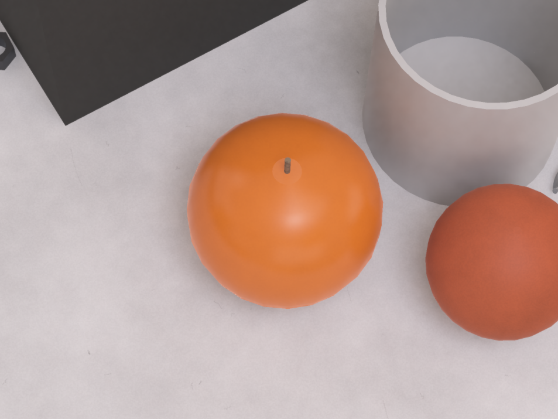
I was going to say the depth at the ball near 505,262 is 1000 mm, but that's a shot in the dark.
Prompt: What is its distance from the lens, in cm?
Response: about 61.3 cm

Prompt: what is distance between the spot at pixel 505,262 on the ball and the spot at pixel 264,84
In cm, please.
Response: about 16.4 cm

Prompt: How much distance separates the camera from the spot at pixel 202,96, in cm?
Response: about 71.4 cm

